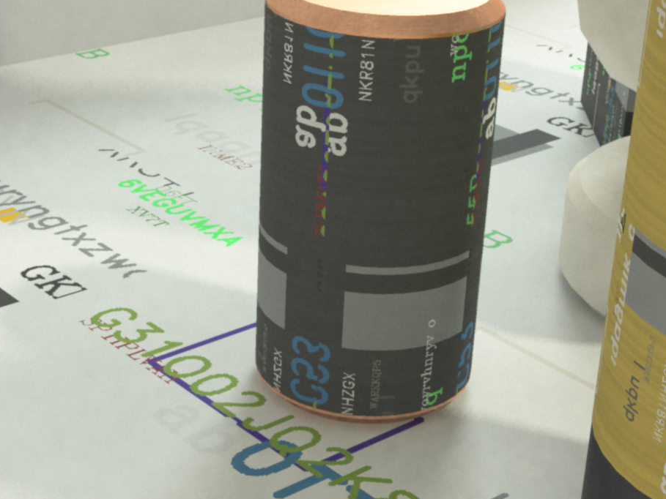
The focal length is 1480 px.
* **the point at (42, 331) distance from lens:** 47 cm
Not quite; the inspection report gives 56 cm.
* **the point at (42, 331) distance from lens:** 56 cm
